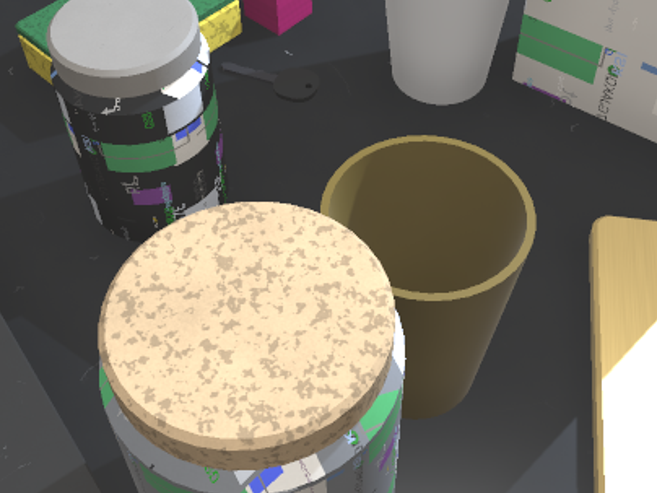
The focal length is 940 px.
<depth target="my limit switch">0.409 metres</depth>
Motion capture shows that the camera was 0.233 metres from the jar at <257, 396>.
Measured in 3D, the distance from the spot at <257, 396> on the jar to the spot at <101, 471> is 0.173 metres.
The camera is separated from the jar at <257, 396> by 0.233 metres.
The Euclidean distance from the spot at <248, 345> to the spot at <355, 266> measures 0.037 metres.
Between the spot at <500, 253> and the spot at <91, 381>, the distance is 0.181 metres.
